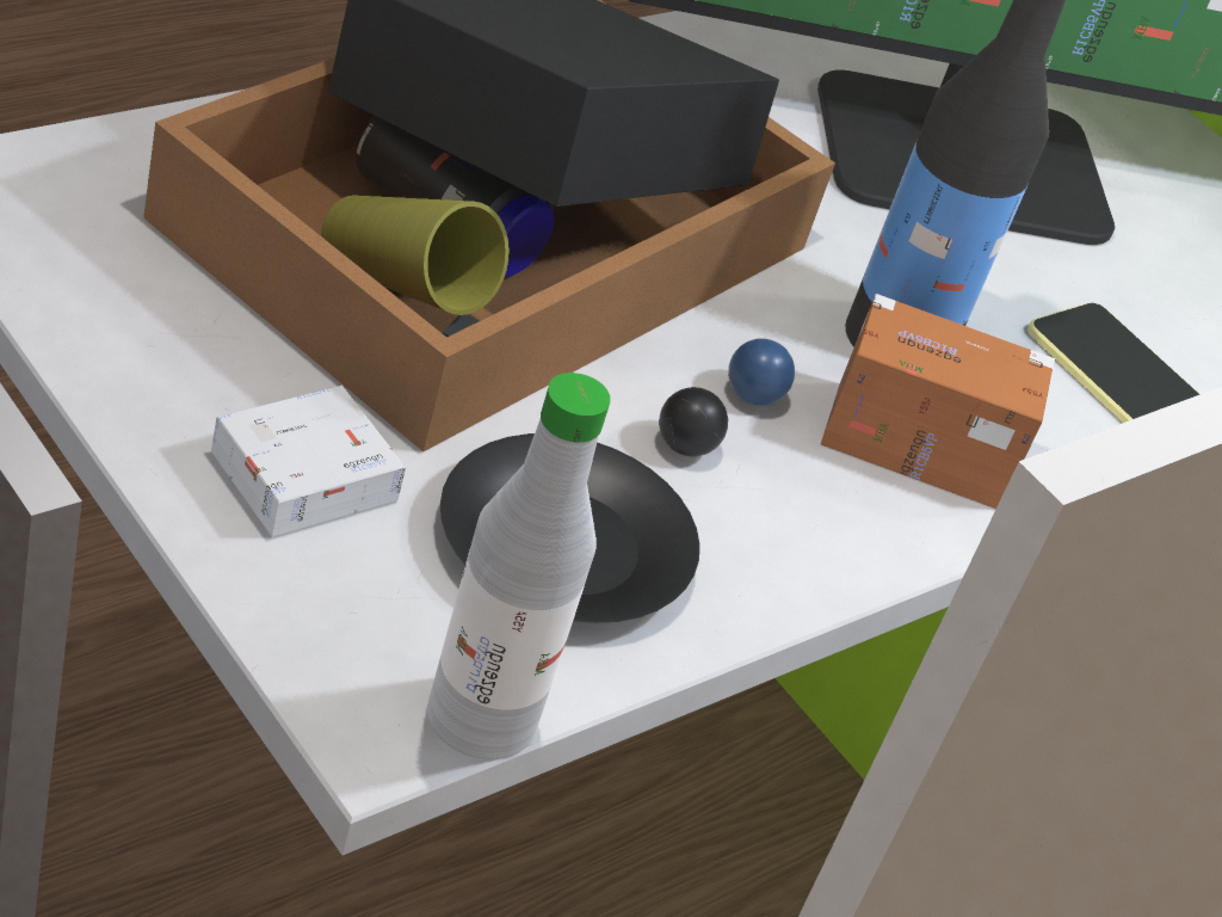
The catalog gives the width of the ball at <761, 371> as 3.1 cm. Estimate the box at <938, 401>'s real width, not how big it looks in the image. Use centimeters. 9.1
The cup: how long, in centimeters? 9
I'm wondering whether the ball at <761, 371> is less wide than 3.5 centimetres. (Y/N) Y
